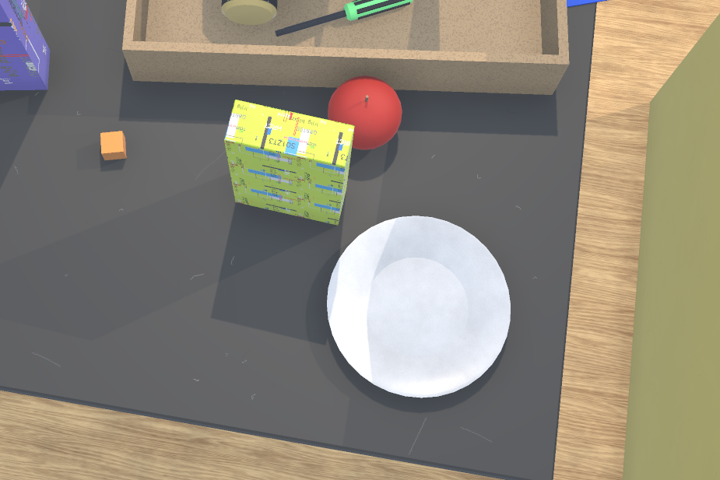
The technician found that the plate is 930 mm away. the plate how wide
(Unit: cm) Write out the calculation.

Depth = 93.0 cm (your figure)
Edge pixels: (353, 241), (484, 372)
Size in pixels = sqrt((484 - 353)^2 + (372 - 241)^2) = 185 px
Focal length ≈ 1180 px
True size = depth * size in pixels / focal length = 93.0 * 185 / 1180 = 14.6 cm
